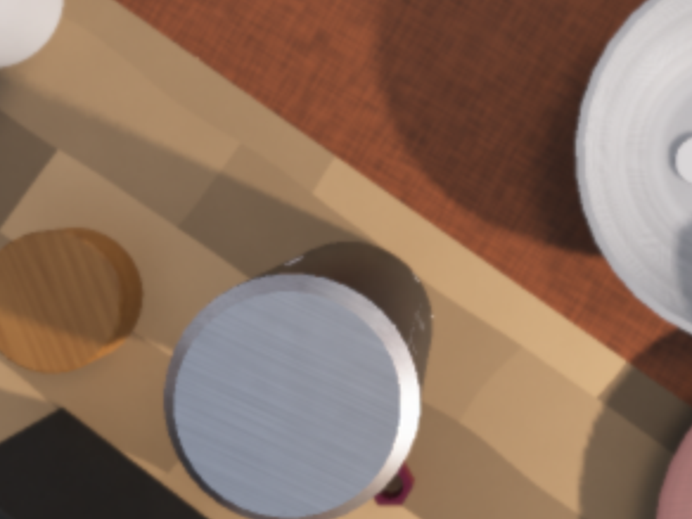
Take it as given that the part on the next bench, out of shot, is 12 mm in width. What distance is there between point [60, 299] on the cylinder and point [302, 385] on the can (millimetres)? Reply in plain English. My estimate is 148 mm.
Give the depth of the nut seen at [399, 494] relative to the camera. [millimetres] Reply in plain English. 338 mm, roughly.
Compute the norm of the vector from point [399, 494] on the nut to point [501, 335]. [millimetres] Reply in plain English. Close to 74 mm.
